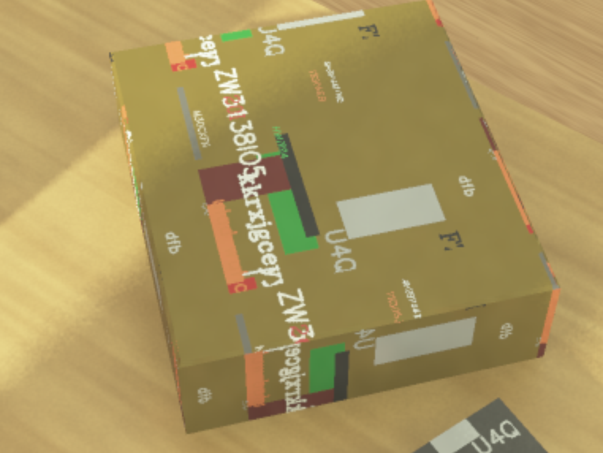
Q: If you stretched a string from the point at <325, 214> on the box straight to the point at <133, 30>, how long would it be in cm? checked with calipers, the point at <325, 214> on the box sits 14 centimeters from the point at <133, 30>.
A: 14 centimeters.
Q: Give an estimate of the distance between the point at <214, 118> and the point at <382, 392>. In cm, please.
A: 9.9 centimeters.
